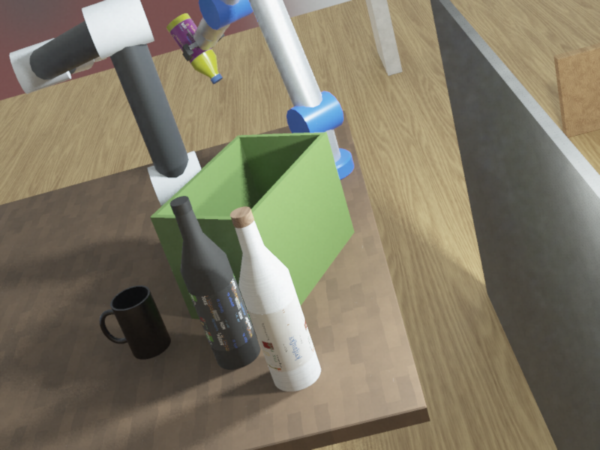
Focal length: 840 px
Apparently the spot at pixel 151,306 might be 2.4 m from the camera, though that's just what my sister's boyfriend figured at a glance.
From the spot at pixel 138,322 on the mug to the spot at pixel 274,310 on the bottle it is 0.32 m.
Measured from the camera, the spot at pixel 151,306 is 1.43 m away.
